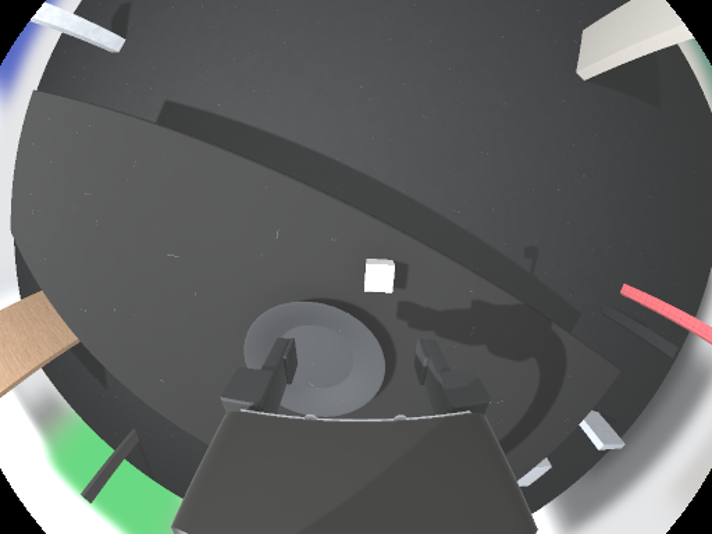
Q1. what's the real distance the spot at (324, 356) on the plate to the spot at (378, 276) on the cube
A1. Around 12.8 centimetres

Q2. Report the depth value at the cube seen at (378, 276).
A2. Around 24.3 centimetres

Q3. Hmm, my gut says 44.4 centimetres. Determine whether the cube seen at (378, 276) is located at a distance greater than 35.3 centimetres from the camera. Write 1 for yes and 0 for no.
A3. 0

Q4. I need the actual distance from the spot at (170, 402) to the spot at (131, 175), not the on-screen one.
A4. Around 40.5 centimetres

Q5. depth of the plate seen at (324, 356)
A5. Around 29.4 centimetres

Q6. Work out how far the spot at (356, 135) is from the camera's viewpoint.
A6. Around 91.4 centimetres

